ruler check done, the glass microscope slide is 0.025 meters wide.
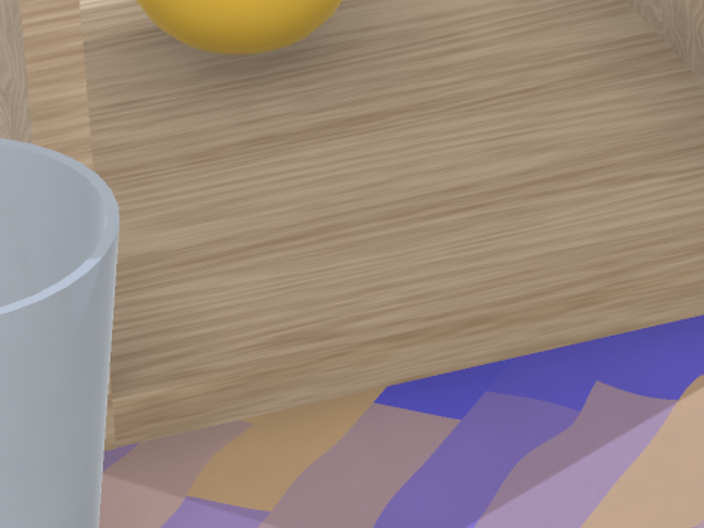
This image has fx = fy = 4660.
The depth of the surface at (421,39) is 1.36 meters.
